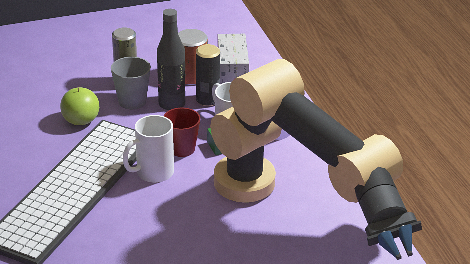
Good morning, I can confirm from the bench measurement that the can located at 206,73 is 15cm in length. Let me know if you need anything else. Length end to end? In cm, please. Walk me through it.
True span ≈ 15.0 cm (your figure)
Answer: 15.0 cm
